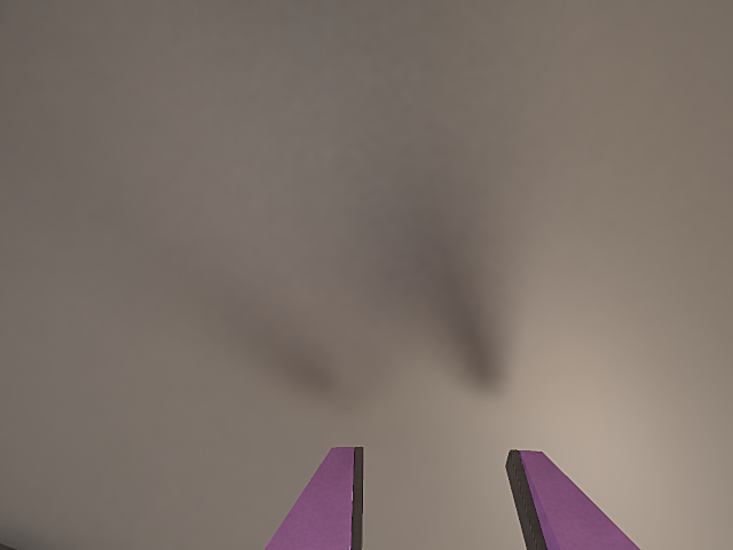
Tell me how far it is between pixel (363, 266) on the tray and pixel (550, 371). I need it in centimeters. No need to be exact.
5
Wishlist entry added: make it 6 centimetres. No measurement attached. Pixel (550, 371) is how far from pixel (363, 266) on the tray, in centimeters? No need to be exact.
5
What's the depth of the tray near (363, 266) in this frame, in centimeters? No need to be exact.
9
